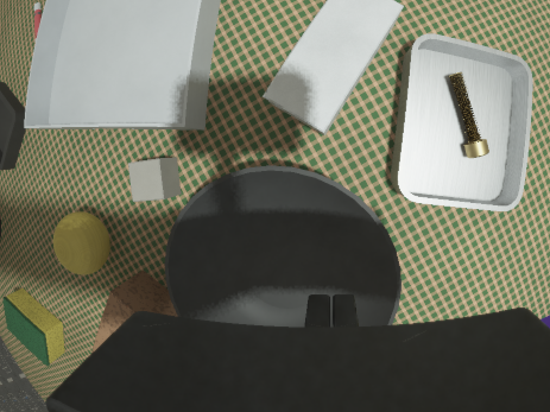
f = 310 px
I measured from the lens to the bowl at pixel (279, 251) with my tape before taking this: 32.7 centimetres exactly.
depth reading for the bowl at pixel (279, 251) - 32.7 centimetres
